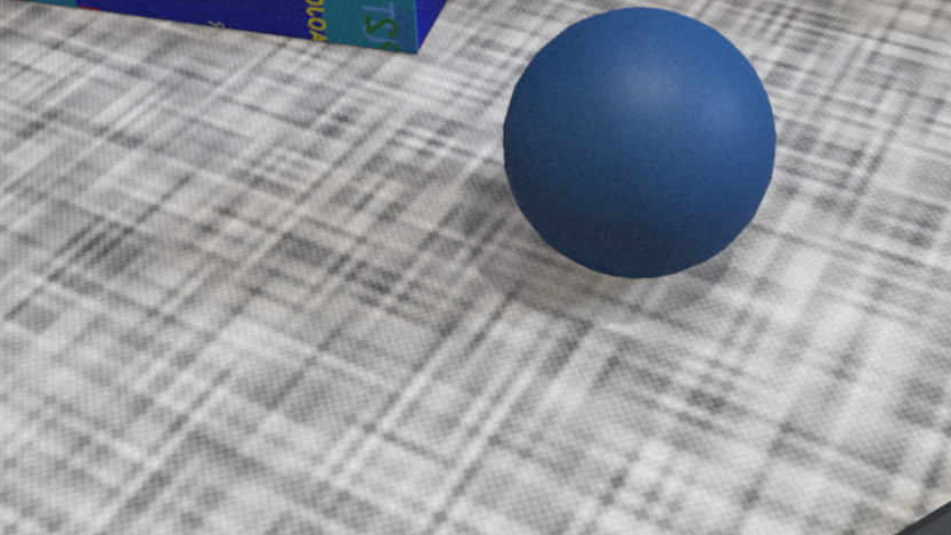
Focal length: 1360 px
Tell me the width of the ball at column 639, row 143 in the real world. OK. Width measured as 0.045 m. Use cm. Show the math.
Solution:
Real size ≈ 4.5 cm (as stated)
There's nothing to calculate: the width is 4.5 cm.
